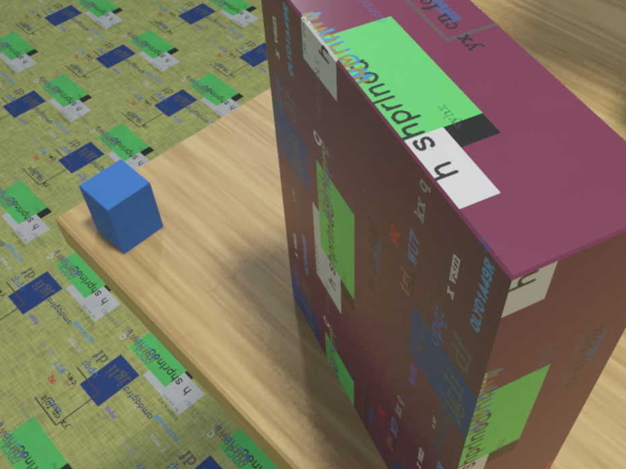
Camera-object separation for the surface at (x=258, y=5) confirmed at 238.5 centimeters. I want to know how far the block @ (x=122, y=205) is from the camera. 48.8 centimeters
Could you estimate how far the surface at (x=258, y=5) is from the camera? 238.5 centimeters
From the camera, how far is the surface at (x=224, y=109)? 205.8 centimeters
